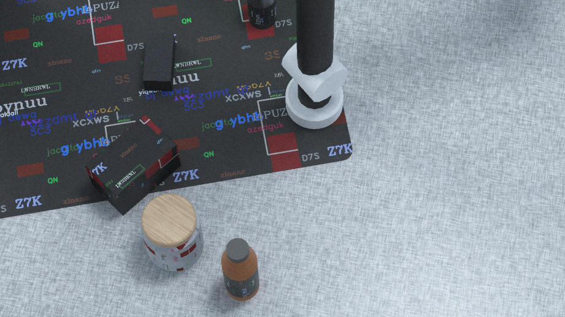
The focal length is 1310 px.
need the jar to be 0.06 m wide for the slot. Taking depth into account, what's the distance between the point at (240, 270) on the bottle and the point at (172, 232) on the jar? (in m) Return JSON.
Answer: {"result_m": 0.11}
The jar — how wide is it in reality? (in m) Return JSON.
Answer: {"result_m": 0.08}
